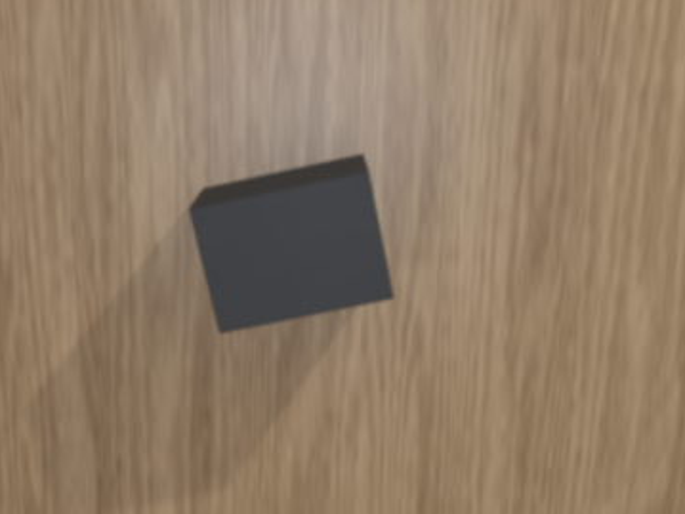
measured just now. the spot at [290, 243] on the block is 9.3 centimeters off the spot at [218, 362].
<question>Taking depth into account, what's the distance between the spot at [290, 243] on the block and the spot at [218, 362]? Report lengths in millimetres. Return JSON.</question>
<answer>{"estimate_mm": 93}</answer>
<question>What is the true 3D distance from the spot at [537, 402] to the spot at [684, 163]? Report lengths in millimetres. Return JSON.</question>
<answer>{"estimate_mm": 125}</answer>
